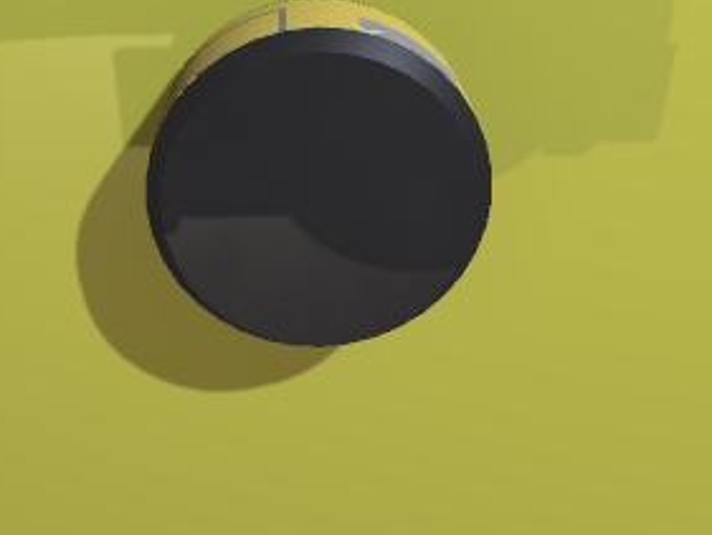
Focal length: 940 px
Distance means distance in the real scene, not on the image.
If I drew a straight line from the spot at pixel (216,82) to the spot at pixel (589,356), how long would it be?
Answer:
Estimated: 15.3 cm.
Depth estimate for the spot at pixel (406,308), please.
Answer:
About 24.6 cm.
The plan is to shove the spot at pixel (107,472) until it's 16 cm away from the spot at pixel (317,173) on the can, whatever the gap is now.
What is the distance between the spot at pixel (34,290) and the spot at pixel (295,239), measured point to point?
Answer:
Around 9.1 cm, point to point.
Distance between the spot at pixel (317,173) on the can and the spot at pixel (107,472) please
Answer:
Approximately 14.6 cm.
